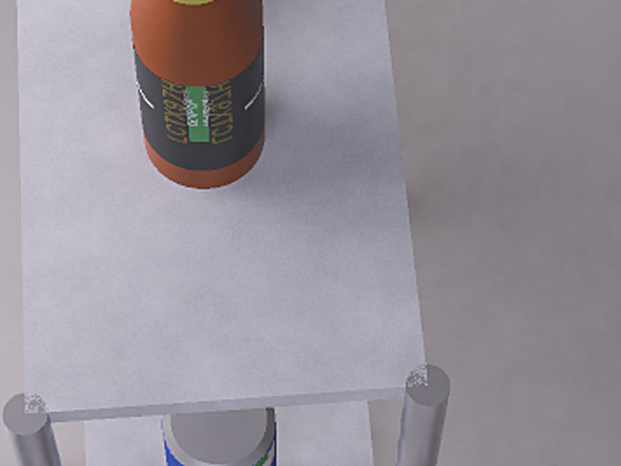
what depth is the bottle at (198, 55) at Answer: about 0.763 m
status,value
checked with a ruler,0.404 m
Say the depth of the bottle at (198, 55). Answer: 0.404 m
